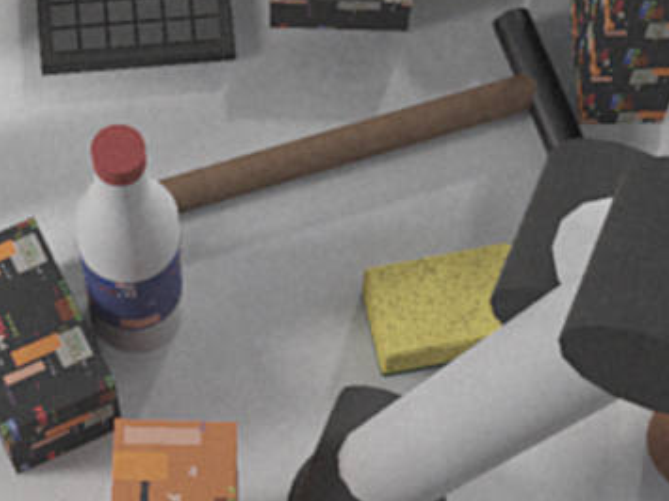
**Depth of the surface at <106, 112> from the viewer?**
Approximately 1.47 m.

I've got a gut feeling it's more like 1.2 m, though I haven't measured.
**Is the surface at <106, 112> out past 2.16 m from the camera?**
No.

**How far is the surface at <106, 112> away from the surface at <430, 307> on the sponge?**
Approximately 0.26 m.

